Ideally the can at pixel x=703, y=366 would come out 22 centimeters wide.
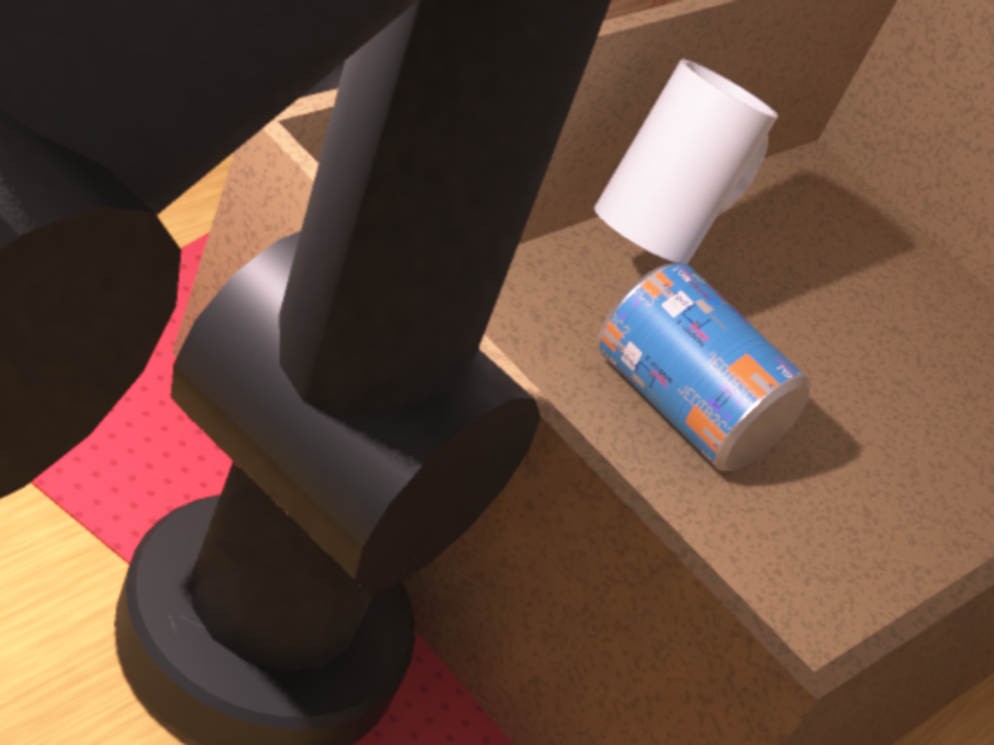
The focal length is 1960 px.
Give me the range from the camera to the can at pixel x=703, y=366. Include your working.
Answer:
True span: about 7.2 cm
Edge pixels: (658, 409), (746, 321)
Span in pixels = sqrt((746 - 658)^2 + (409 - 321)^2) = 124 px
Distance from the camera = focal length * true span / span in pixels = 1960 * 7.2 / 124 = 113.8 cm
